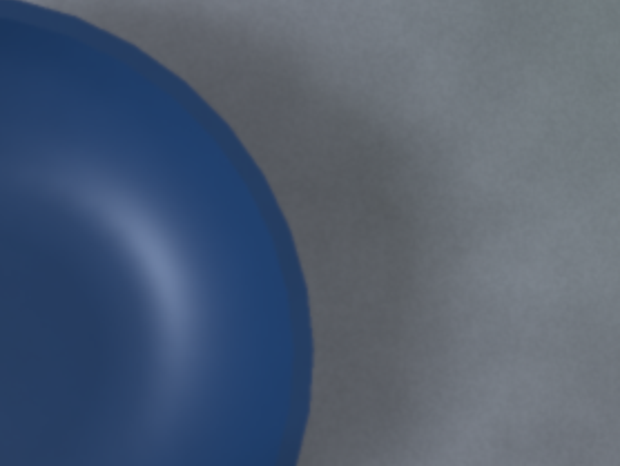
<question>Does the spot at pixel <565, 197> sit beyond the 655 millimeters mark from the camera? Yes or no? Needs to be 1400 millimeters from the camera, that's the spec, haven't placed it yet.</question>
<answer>no</answer>
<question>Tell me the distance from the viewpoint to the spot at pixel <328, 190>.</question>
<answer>164 millimeters or so.</answer>
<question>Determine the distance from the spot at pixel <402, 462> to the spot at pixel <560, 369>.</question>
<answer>I'd say 33 millimeters.</answer>
